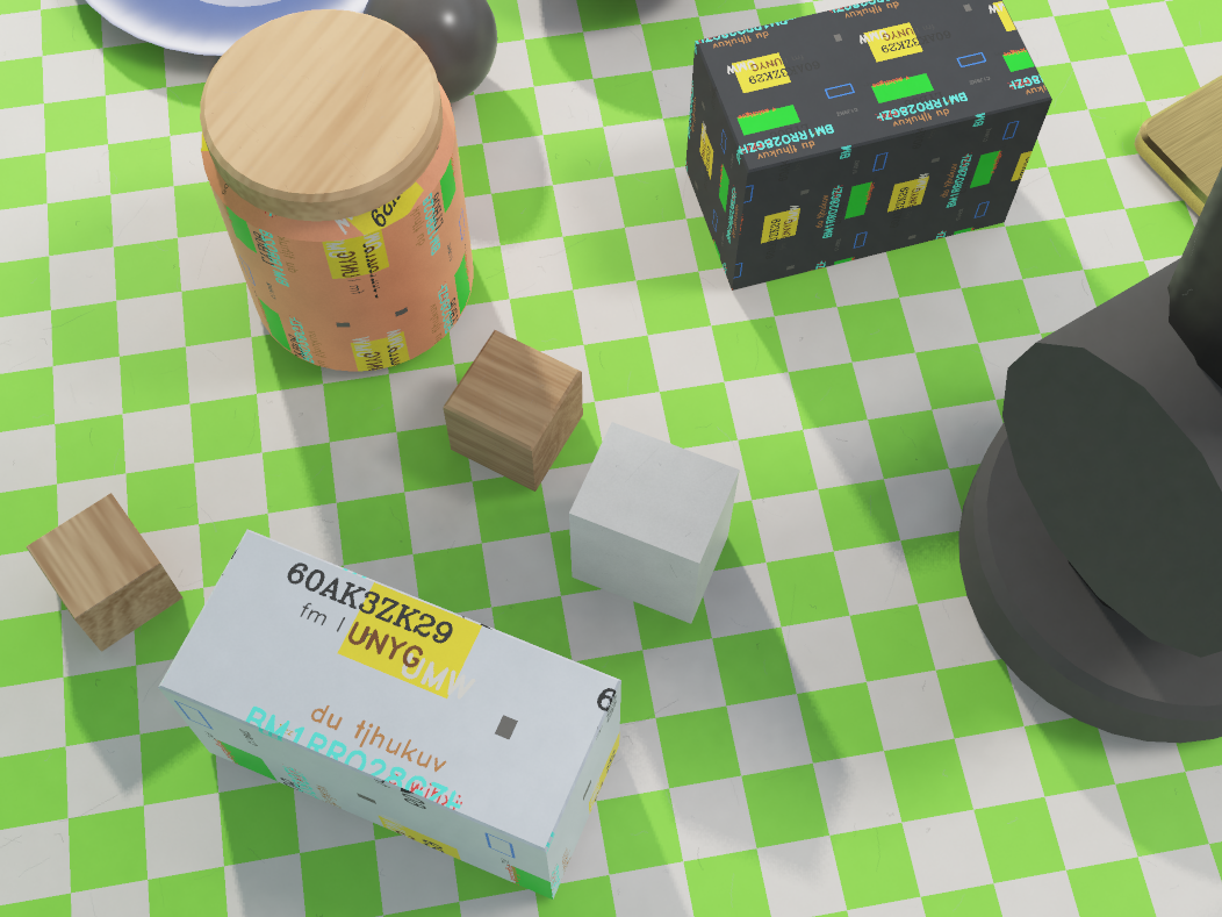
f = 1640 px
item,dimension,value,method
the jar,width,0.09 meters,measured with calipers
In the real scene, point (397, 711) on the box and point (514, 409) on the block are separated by 0.14 meters, point to point.
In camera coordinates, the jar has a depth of 0.57 meters.
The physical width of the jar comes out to 0.09 meters.
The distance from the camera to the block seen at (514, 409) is 0.63 meters.
